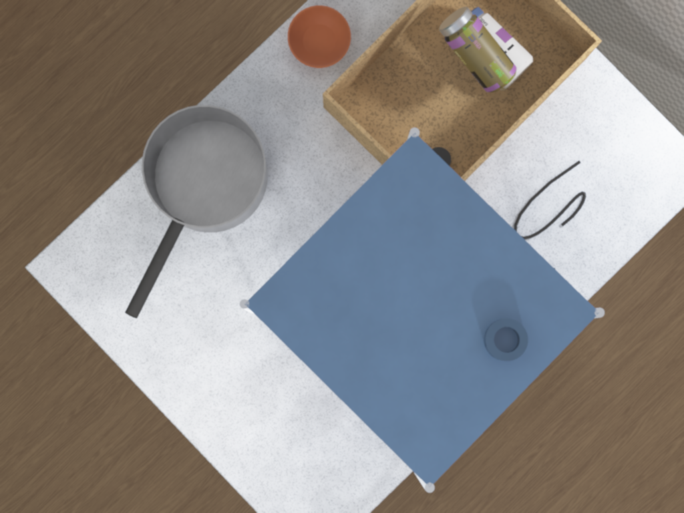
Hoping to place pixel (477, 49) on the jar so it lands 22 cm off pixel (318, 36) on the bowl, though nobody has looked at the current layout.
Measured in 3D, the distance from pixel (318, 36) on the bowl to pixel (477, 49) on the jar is 30 cm.
